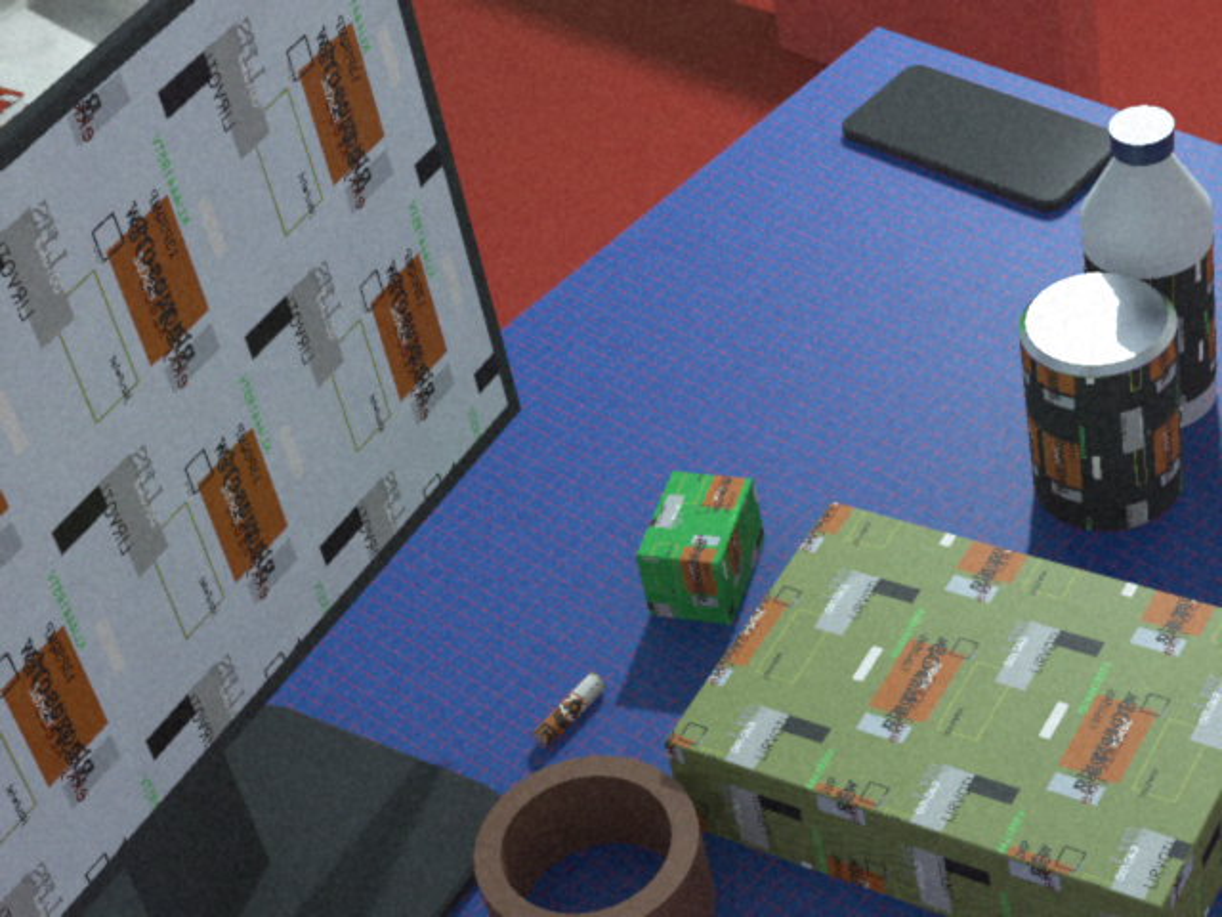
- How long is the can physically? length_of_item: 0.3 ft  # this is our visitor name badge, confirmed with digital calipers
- 0.4 ft
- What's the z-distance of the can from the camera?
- 4 ft
